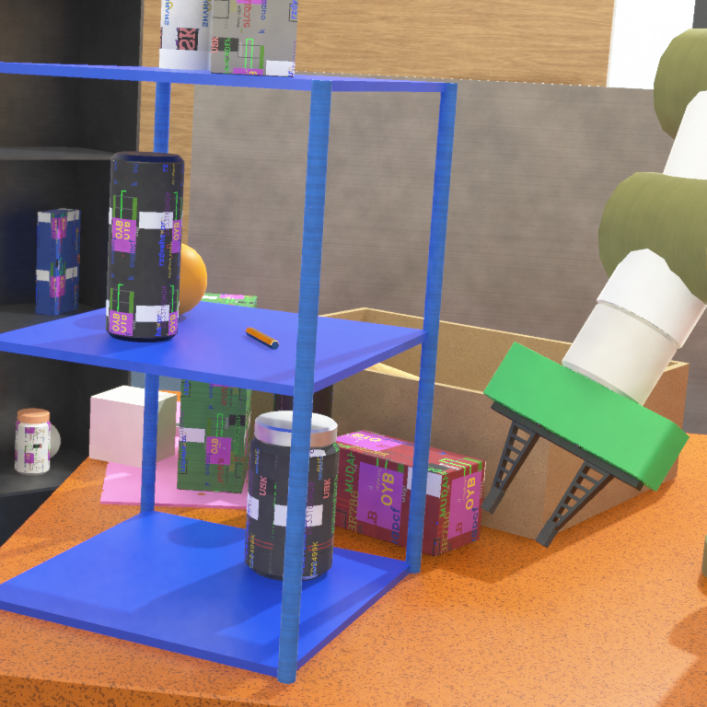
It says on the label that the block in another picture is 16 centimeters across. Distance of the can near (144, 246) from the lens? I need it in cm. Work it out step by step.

Real size ≈ 5.1 cm
Endpoints: (109, 246), (180, 248)
Size in the image = √((180 − 109)² + (248 − 246)²) = 71 px
Focal length ≈ 1460 px
Distance = focal length × real size ÷ size in the image = 1460 × 5.1 ÷ 71 = 104.9 cm
